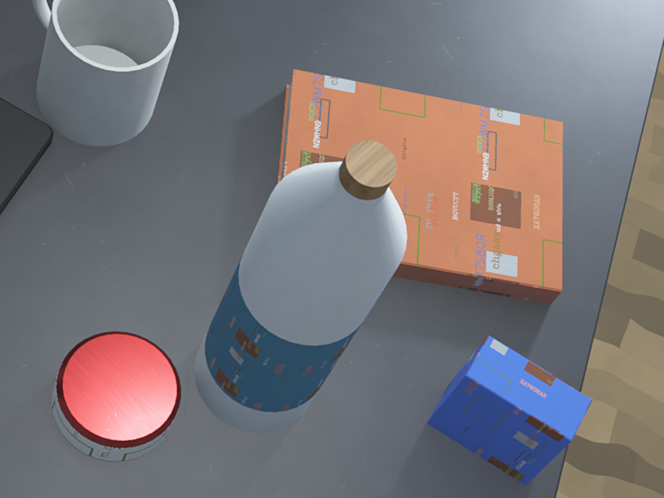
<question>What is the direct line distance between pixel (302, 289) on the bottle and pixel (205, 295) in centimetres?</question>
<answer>around 24.5 cm</answer>
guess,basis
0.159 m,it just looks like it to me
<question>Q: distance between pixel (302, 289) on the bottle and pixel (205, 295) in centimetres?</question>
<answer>around 24.5 cm</answer>
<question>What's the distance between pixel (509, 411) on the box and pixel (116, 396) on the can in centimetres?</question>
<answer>around 26.7 cm</answer>
